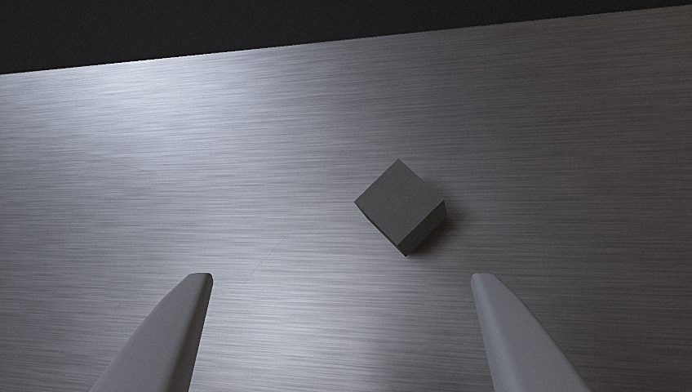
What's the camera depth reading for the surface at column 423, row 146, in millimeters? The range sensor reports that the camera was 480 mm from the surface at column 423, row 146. 480 mm
